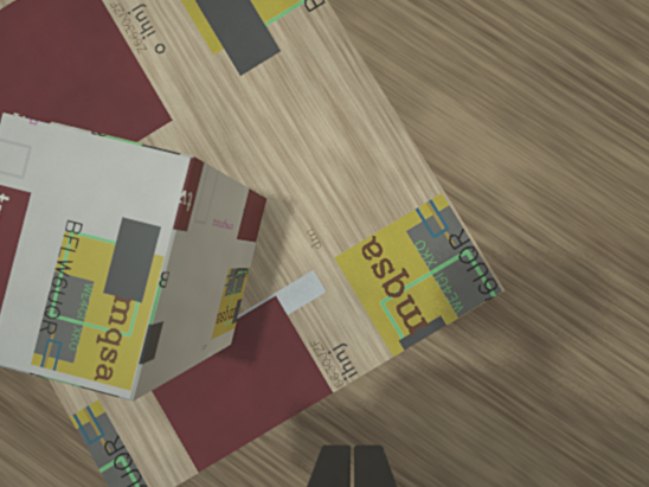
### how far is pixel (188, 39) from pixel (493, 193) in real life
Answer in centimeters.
16.6 centimetres

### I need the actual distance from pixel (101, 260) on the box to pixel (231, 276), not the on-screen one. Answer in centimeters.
6.7 centimetres

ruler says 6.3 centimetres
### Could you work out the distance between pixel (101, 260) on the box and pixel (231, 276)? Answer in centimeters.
6.3 centimetres

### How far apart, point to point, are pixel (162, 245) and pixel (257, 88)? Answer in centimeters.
11.3 centimetres

